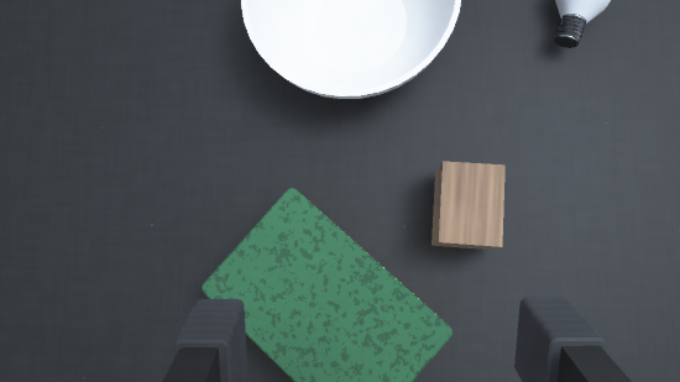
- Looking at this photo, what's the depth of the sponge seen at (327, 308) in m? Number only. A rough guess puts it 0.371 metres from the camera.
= 0.279
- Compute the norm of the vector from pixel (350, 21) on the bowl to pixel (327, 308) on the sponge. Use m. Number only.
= 0.173
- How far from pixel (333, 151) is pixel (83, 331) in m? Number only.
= 0.185
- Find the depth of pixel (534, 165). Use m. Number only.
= 0.312
